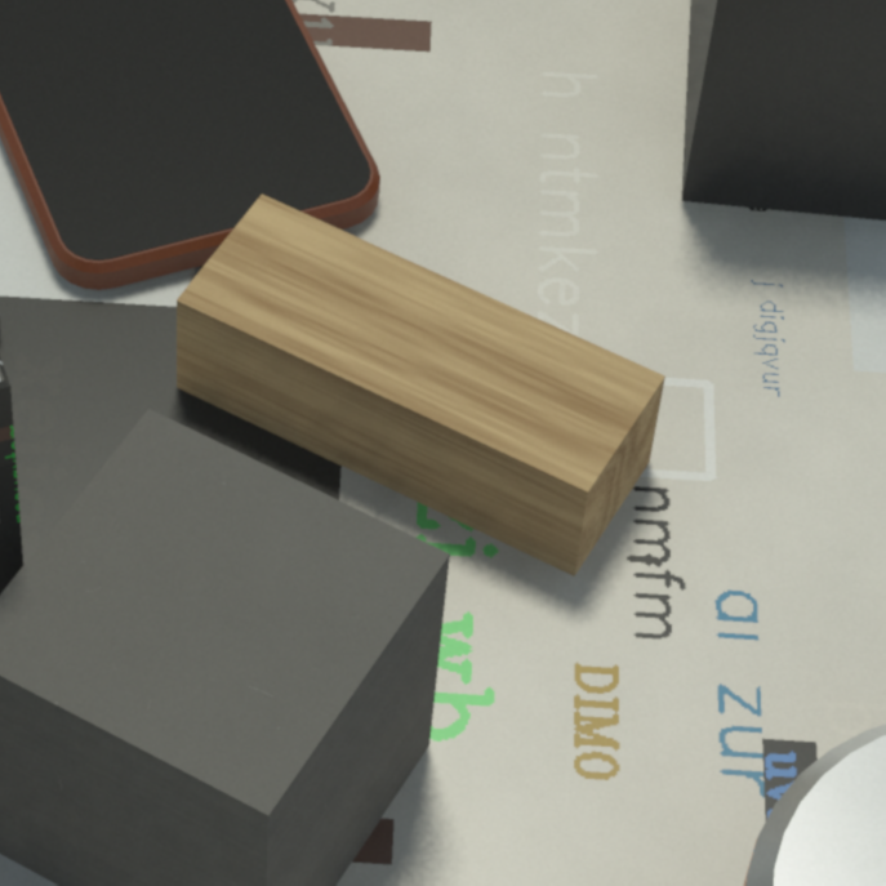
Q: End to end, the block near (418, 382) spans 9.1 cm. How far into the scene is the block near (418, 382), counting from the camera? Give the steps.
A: Actual size: about 9.1 cm (given)
Endpoints: (196, 274), (634, 483)
Size in pixels = sqrt((634 - 196)^2 + (483 - 274)^2) = 485 px
Focal length: about 3190 px
Distance = focal length * actual size / size in pixels = 3190 * 9.1 / 485 = 59.9 cm
